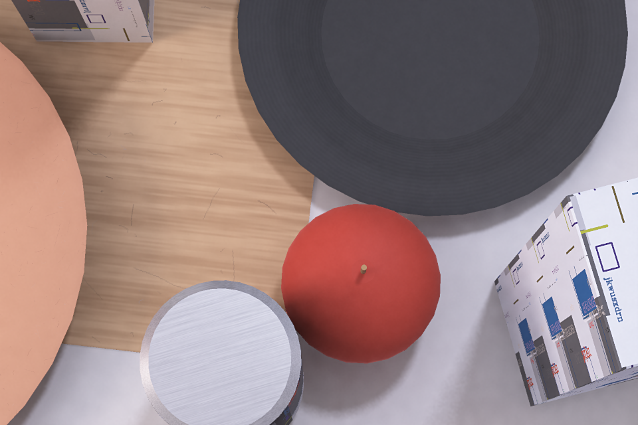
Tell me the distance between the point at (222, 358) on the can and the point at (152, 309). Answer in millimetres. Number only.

135

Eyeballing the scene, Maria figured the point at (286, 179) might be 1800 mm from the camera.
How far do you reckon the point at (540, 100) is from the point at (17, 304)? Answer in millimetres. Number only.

283

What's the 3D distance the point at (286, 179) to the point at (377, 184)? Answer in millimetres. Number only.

48

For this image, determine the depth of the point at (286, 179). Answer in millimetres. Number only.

676

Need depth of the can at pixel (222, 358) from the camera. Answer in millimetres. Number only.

535

